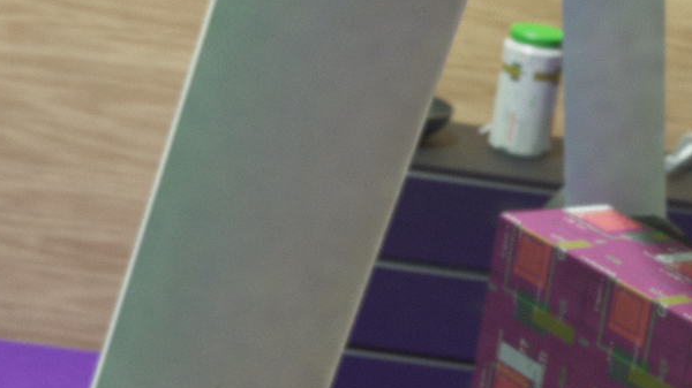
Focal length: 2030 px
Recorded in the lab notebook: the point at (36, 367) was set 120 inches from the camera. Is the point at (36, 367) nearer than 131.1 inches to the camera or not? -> Yes
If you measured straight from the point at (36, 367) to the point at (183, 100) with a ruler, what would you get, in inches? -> 104 inches
